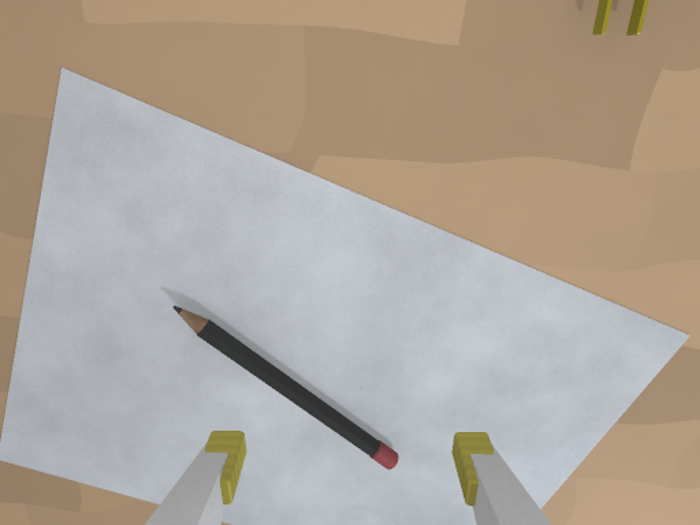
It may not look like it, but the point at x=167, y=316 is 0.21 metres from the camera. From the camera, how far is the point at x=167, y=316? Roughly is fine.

0.21 metres.

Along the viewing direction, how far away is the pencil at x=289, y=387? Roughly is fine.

Approx. 0.22 metres.

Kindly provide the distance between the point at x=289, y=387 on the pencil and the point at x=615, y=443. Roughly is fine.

Approx. 0.18 metres.

